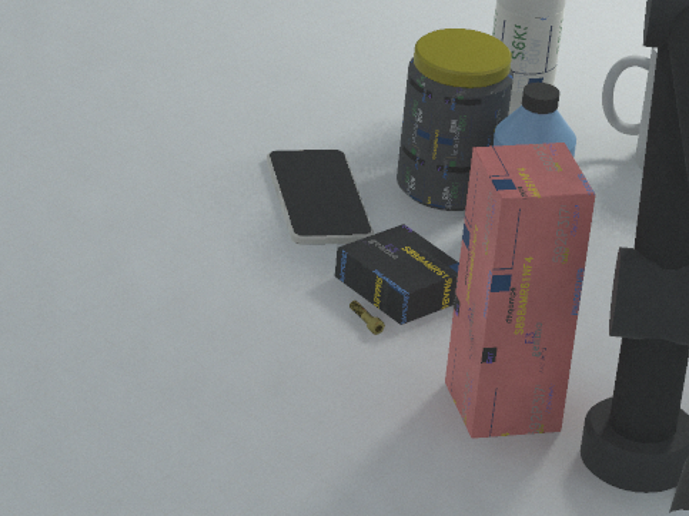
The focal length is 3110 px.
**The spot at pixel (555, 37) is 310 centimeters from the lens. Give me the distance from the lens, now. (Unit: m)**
3.1 metres.

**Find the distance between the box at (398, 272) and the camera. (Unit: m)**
2.83 metres.

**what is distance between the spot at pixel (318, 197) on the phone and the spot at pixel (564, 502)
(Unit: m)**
0.5 metres.

